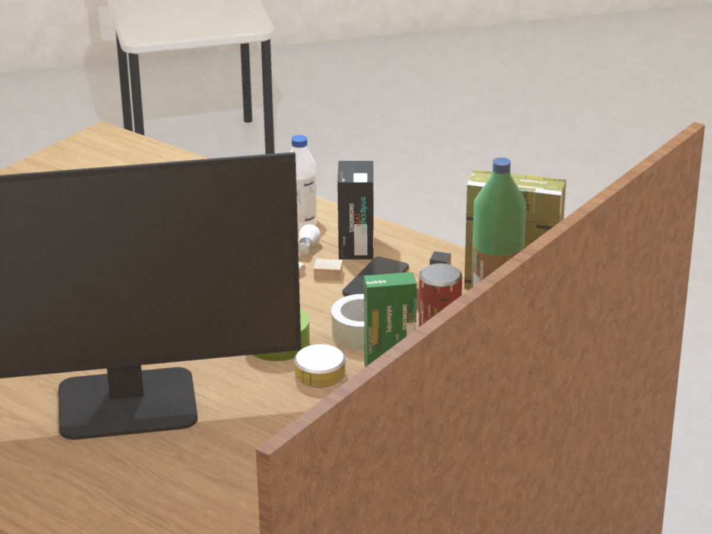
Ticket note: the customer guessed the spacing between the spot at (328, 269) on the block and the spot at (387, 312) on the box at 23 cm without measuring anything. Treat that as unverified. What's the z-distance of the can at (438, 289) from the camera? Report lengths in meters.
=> 2.85
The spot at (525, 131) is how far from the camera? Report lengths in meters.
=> 5.26
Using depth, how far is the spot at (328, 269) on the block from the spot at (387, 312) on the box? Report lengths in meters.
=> 0.34
